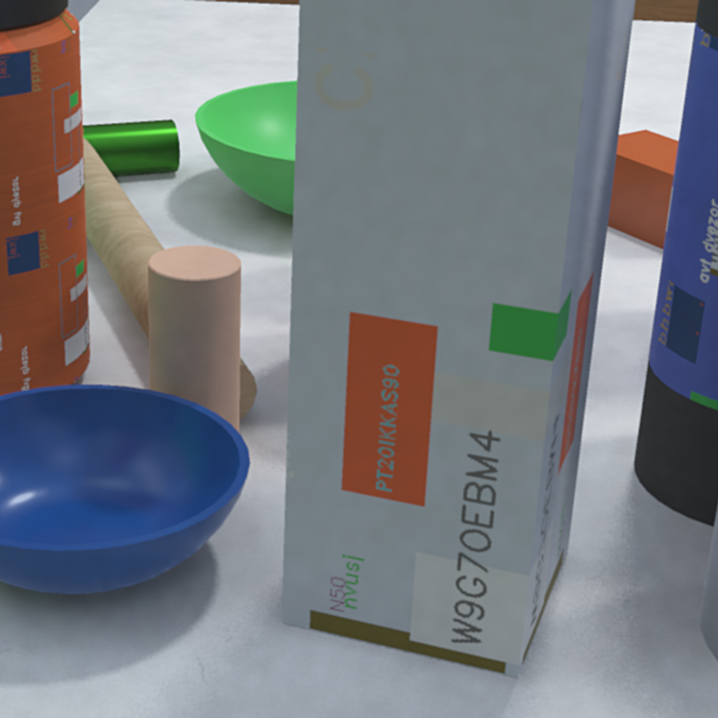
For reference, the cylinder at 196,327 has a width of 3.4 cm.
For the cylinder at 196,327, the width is 3.4 cm.
